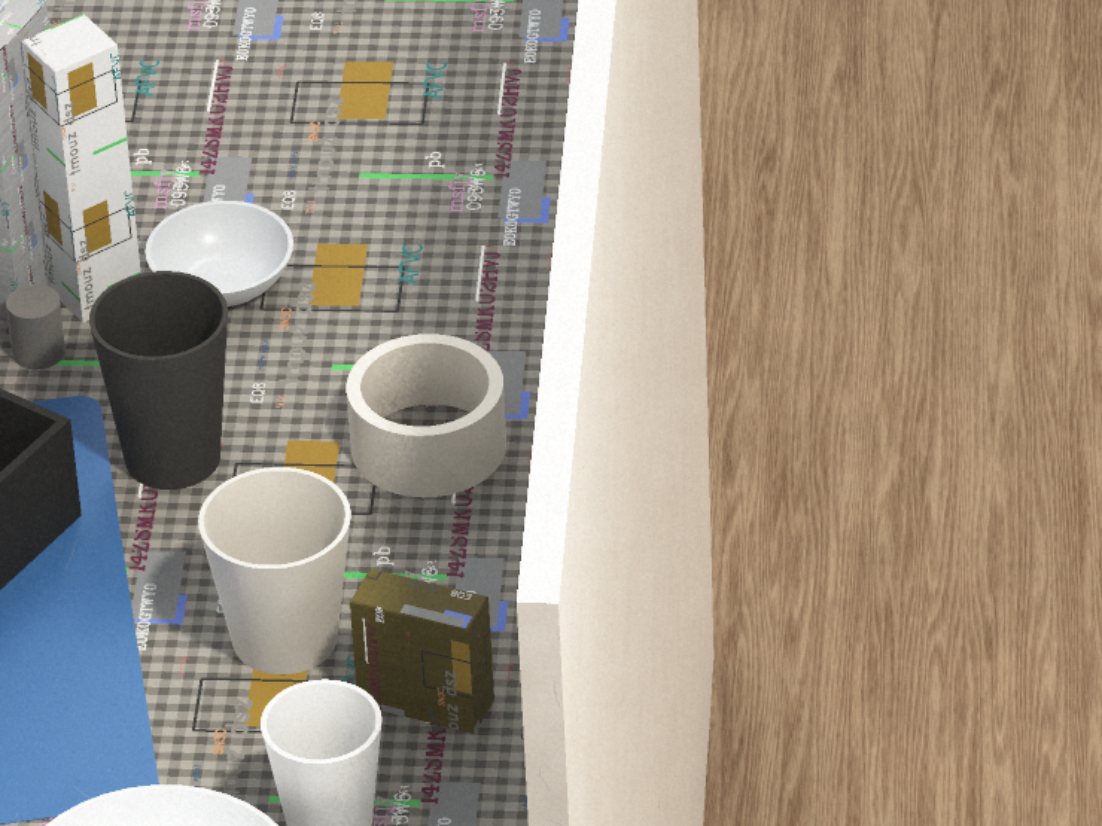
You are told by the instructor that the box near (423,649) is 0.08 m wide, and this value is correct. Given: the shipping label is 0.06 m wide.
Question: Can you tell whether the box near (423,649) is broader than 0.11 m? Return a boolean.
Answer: false

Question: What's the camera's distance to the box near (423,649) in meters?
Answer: The camera is separated from the box near (423,649) by 3.3 m.

